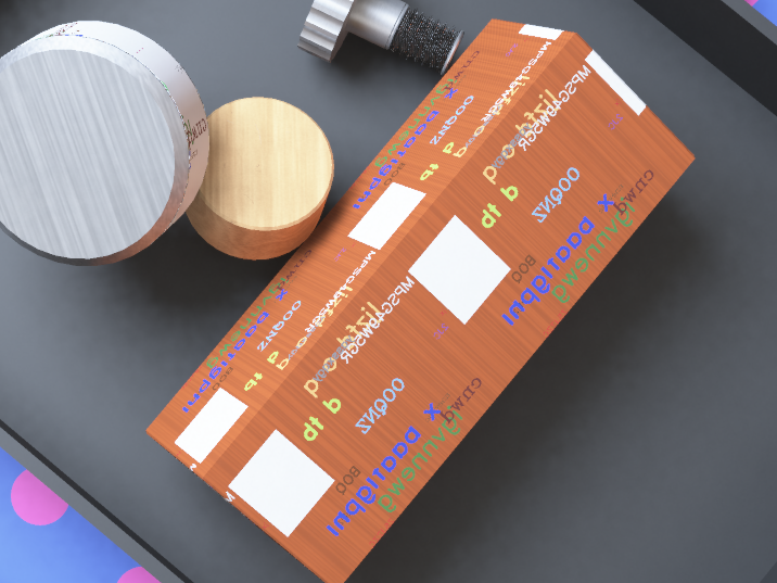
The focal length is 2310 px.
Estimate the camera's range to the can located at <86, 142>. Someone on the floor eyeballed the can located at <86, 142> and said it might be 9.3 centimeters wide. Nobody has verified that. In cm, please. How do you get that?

Physical size ≈ 8.8 cm
Endpoints: (0, 227), (171, 56)
Apparent size = √((171 − 0)² + (227 − 56)²) = 242 px
Depth = focal length × physical size / apparent size = 2310 × 8.8 / 242 = 84.0 cm
